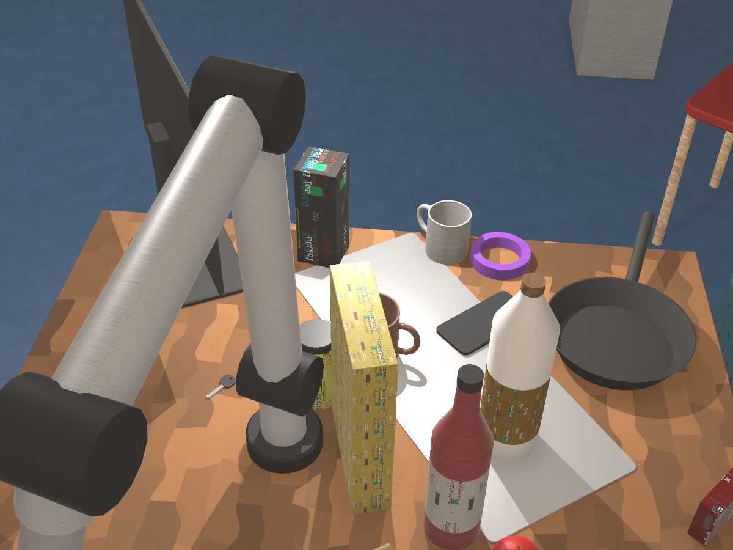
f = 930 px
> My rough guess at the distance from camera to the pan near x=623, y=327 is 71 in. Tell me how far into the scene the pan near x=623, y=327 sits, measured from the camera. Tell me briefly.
The depth at the pan near x=623, y=327 is 61.1 in.
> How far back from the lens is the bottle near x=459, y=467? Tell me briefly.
The bottle near x=459, y=467 is at a depth of 44 in.
